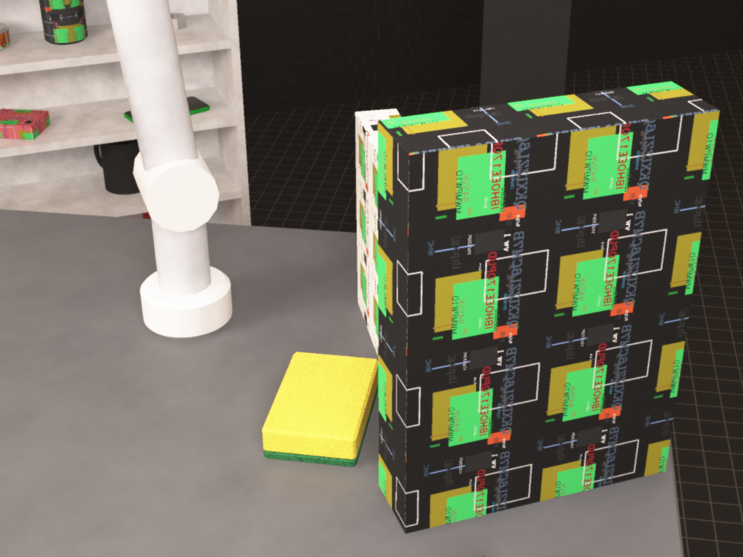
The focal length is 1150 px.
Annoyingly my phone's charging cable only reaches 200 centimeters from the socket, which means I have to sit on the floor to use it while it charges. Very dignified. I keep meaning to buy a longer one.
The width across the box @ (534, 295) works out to 20.2 centimeters.
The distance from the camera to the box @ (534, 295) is 69.9 centimeters.
